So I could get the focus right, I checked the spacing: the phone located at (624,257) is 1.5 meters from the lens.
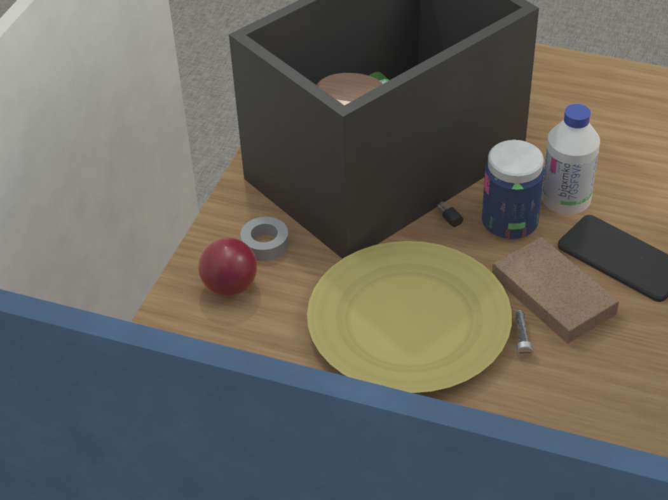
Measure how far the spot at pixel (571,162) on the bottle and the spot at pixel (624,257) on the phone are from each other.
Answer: 0.13 meters
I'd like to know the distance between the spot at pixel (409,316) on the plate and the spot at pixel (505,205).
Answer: 0.18 meters
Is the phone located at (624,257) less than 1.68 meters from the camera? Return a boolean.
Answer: True
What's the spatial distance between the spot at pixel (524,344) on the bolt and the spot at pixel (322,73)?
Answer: 0.45 meters
